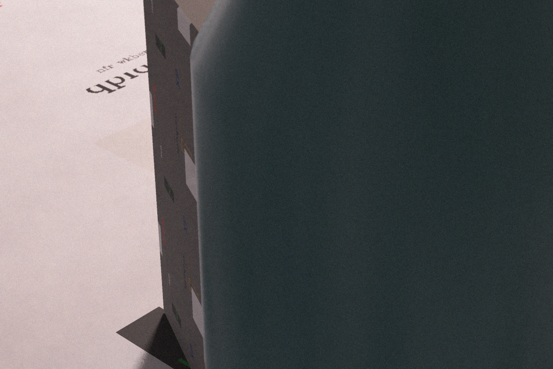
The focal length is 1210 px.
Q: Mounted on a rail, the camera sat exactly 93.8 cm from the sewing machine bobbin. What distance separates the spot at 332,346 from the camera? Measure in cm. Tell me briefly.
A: 23.2 cm or so.
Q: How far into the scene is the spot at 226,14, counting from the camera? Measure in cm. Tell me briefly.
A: About 23.1 cm.
